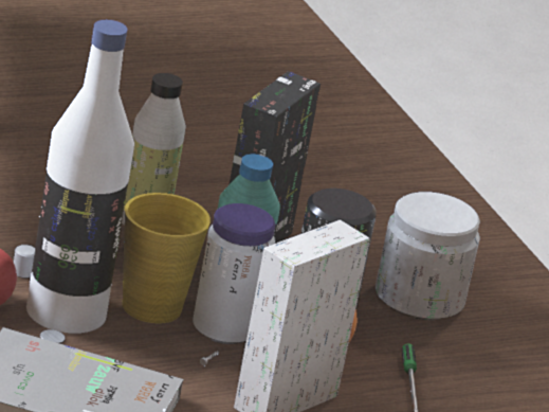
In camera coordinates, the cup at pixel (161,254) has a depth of 2.97 m.
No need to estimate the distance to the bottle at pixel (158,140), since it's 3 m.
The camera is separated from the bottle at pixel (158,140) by 3 m.
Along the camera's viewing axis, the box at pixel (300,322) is 2.75 m out.
